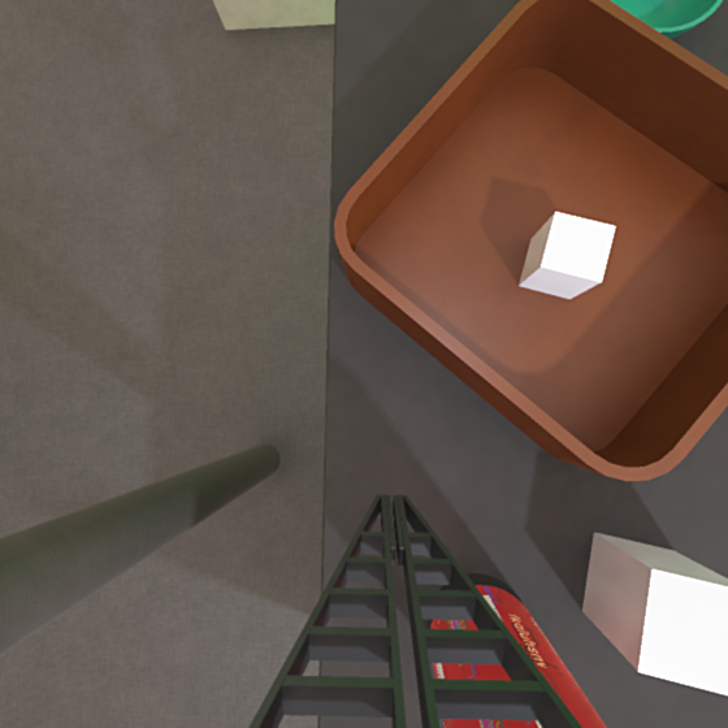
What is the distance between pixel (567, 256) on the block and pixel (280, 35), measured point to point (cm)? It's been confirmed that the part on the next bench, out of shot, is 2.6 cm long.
136.3 cm
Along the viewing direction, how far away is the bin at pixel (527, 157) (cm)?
25.7 cm
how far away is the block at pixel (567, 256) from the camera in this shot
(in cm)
21.1 cm
